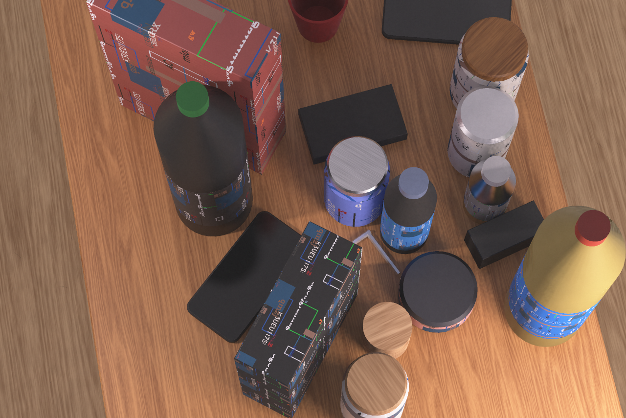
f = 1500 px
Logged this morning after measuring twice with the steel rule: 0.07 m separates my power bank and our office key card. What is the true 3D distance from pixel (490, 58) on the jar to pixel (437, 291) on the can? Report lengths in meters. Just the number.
0.26
